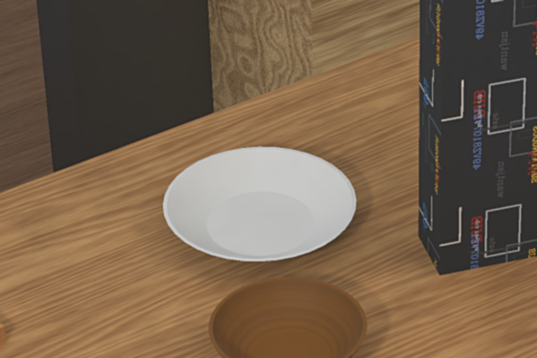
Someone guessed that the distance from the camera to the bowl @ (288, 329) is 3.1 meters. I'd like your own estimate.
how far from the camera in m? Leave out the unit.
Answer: 2.05
